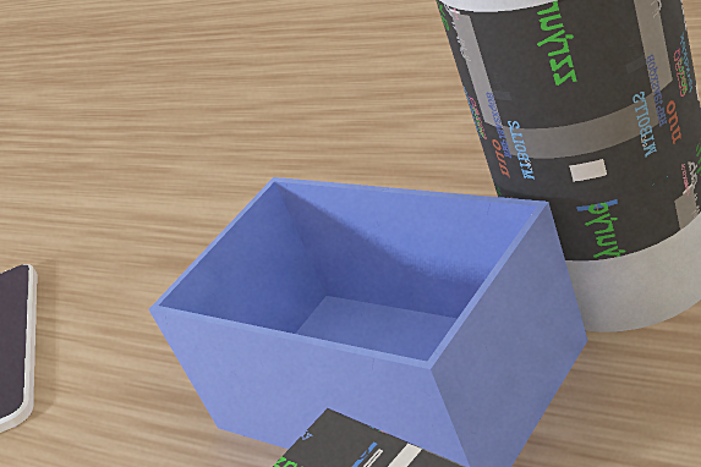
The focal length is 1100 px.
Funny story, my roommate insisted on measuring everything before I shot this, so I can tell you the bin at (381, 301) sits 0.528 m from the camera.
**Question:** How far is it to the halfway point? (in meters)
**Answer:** 0.264

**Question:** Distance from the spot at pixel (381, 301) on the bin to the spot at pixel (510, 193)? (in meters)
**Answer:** 0.105

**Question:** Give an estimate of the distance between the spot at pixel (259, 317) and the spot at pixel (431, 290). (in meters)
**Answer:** 0.081

